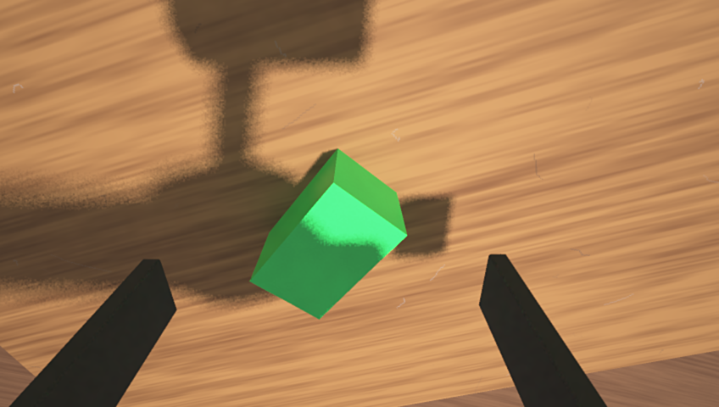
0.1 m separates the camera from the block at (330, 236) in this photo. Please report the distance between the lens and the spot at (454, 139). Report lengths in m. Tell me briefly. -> 0.116 m.
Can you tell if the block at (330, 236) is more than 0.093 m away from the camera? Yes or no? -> yes
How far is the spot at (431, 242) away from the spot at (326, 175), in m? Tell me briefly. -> I get 0.055 m.
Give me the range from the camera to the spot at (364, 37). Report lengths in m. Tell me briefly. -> Depth: 0.101 m.
